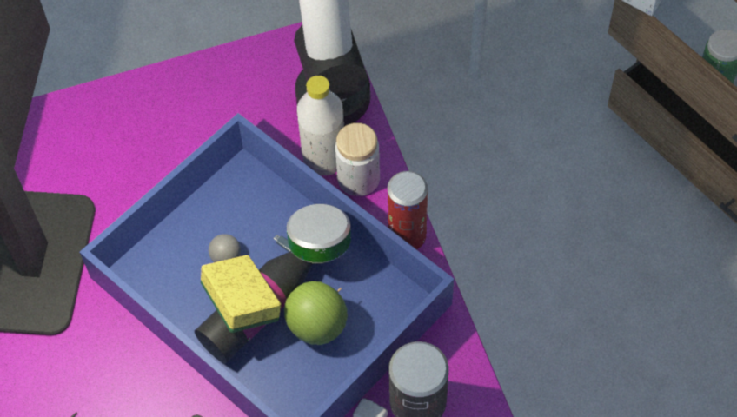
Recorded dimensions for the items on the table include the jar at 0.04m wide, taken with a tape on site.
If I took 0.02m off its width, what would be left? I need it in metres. 0.02
